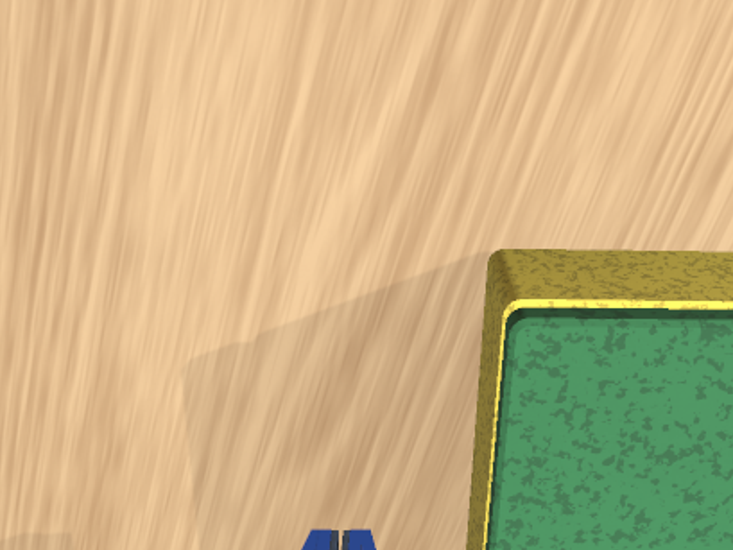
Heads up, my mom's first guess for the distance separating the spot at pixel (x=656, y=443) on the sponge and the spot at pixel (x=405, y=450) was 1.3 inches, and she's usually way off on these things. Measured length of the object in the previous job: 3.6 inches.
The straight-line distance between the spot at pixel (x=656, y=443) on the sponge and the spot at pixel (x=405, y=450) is 2.3 inches.
